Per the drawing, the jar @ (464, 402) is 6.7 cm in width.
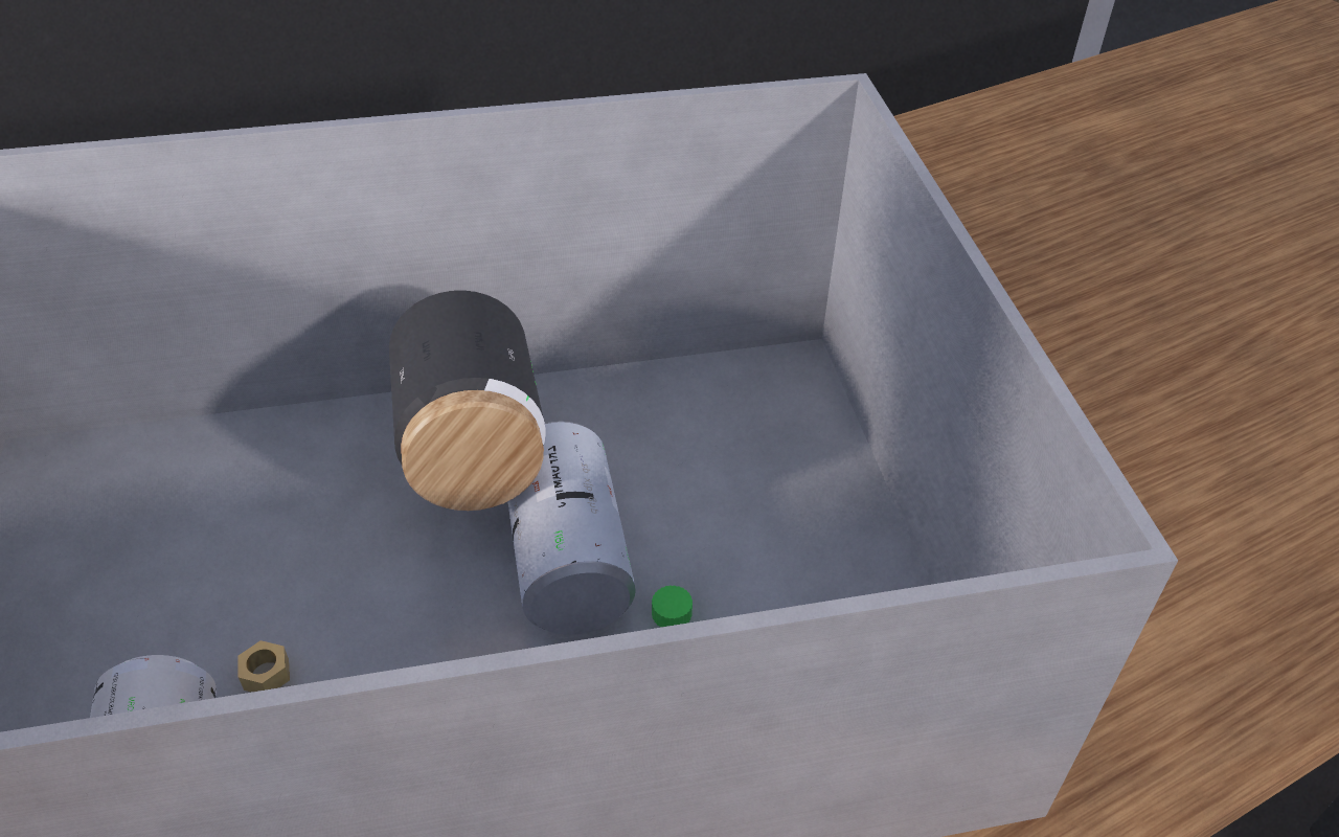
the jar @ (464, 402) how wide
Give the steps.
Actual size ≈ 6.7 cm, as given
So the width is 6.7 cm.
